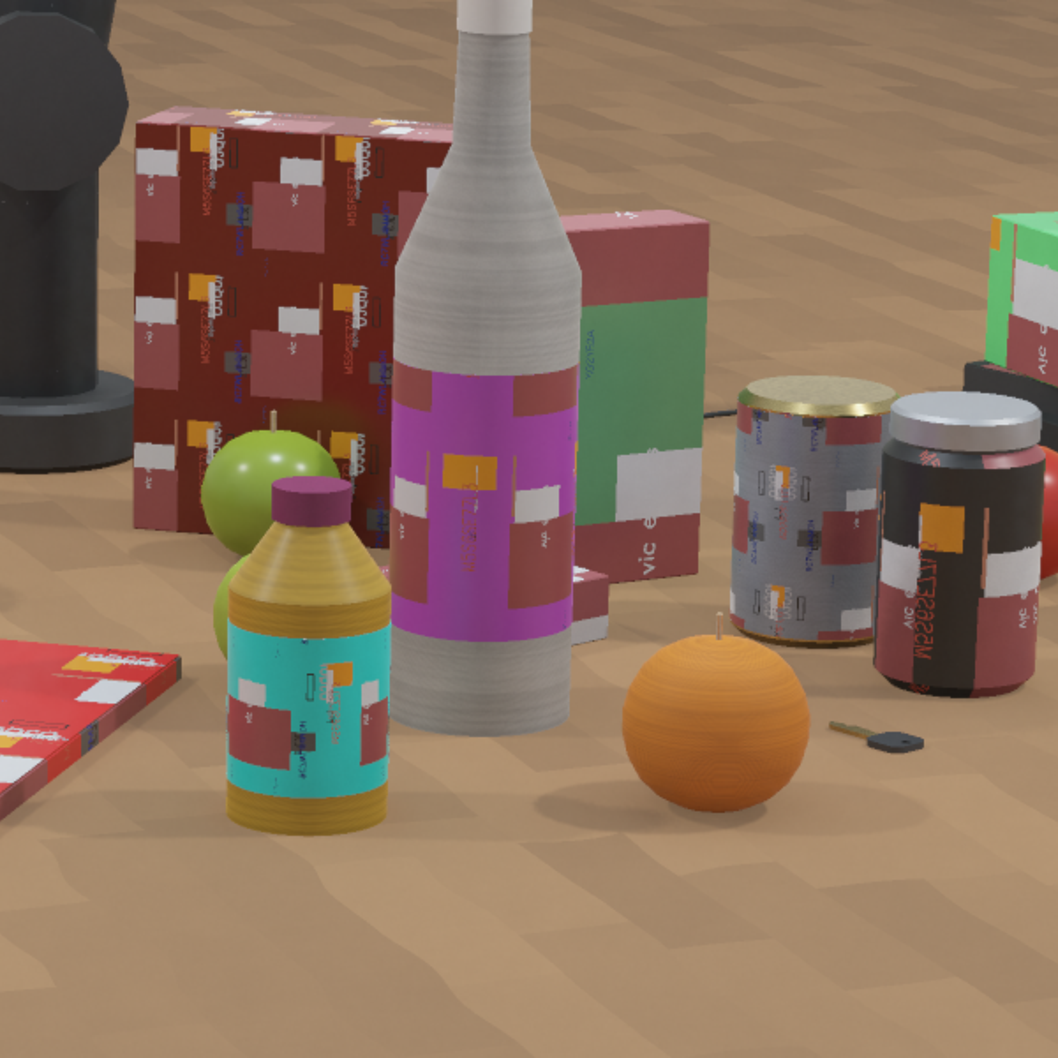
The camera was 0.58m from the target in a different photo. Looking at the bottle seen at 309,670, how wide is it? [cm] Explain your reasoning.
Distance ≈ 175.0 cm
Edges: (227, 654), (388, 657)
Size in the image = √((388 − 227)² + (657 − 654)²) = 161 px
Focal length ≈ 4650 px
Real size = distance × size in the image ÷ focal length = 175.0 × 161 ÷ 4650 = 6.1 cm
